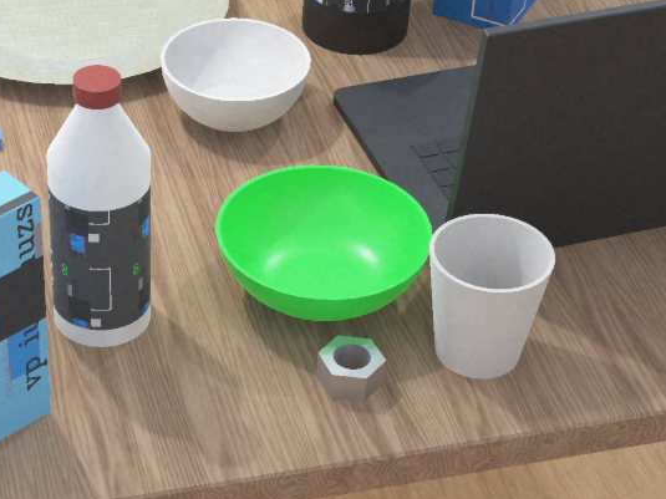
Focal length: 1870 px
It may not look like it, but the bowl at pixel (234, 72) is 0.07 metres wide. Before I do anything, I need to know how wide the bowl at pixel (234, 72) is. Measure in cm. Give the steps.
True size ≈ 7.0 cm, as given
Answer: 7.0 cm
